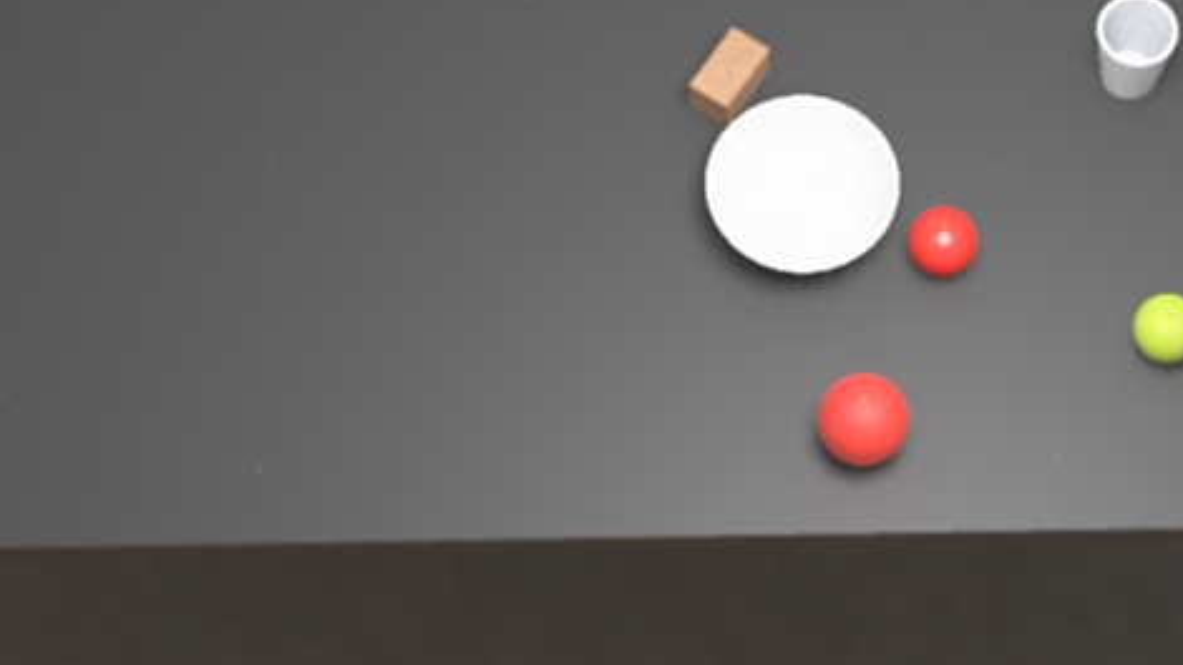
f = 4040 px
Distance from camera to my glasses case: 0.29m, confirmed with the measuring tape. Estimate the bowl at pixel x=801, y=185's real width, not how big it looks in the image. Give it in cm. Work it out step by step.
Depth ≈ 357.5 cm
Endpoints: (708, 185), (897, 185)
Size in the image = 897 − 708 = 189 px
Real size = depth × size in the image ÷ focal length = 357.5 × 189 ÷ 4040 = 16.7 cm
